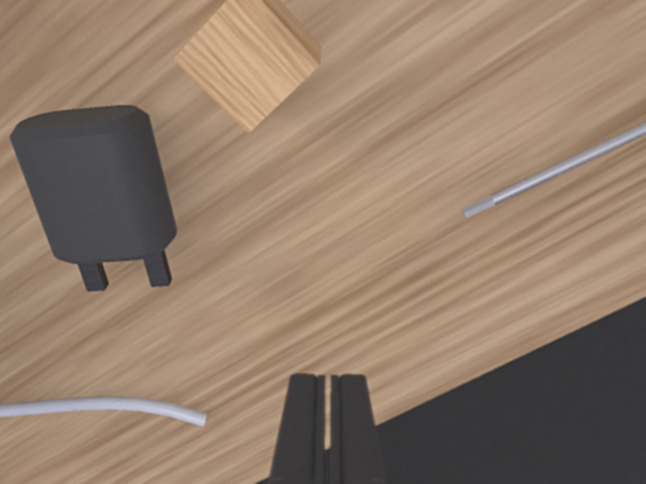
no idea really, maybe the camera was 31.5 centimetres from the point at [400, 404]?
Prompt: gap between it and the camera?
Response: It's about 22.8 centimetres away.

